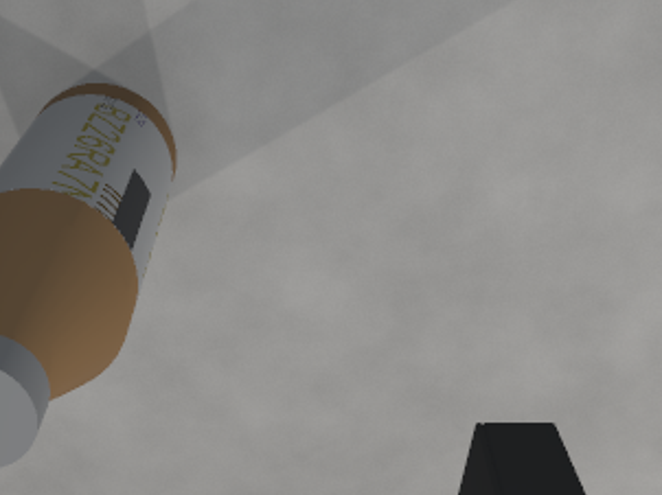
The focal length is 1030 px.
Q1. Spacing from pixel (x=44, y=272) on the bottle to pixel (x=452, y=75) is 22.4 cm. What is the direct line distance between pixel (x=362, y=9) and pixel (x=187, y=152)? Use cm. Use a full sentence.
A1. Measured in 3D, the distance from pixel (x=362, y=9) to pixel (x=187, y=152) is 10.1 cm.

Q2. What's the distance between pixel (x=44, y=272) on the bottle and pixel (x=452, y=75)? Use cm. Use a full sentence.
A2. The 3D distance between pixel (x=44, y=272) on the bottle and pixel (x=452, y=75) comes to 22.4 cm.

